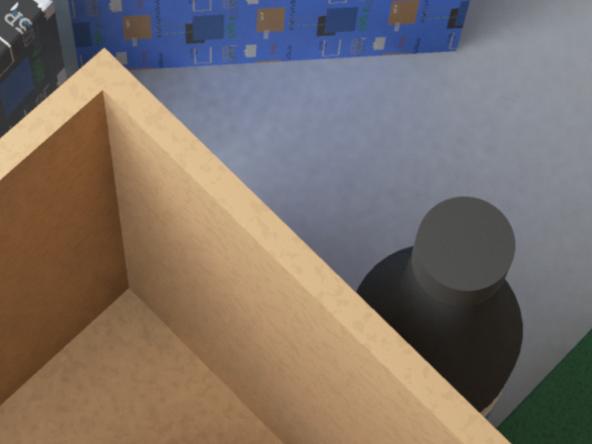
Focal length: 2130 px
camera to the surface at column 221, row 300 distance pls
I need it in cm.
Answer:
76 centimeters
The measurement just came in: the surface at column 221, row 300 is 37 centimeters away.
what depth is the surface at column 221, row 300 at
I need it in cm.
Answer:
37 centimeters
